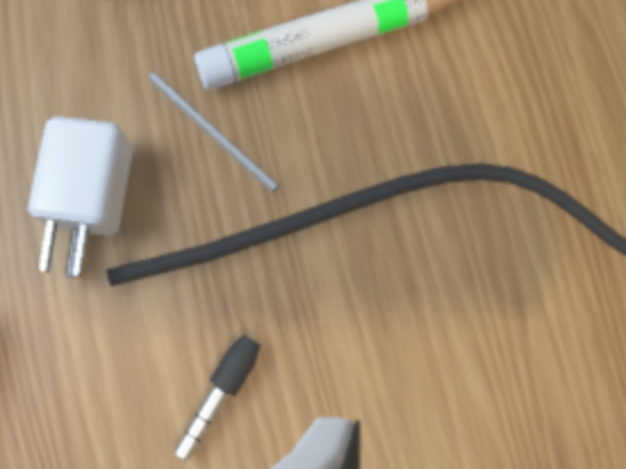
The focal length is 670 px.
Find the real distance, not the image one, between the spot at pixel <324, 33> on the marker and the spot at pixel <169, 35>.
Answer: 6.5 centimetres
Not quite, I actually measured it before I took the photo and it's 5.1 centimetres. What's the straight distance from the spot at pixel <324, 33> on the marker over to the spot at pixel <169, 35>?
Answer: 5.1 centimetres
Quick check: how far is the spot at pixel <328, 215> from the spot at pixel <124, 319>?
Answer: 6.8 centimetres
